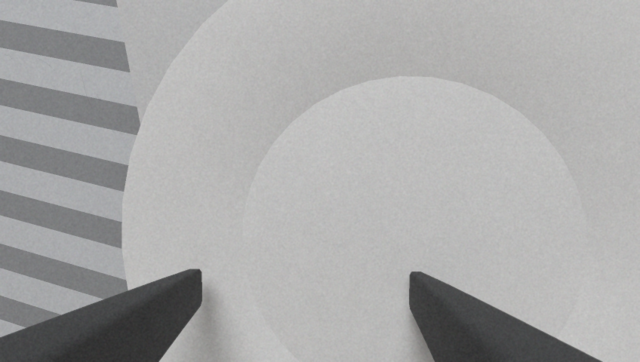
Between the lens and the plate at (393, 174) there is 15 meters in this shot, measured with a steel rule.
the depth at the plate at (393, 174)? 15 meters can't be right. It looks like about 0.141 meters.
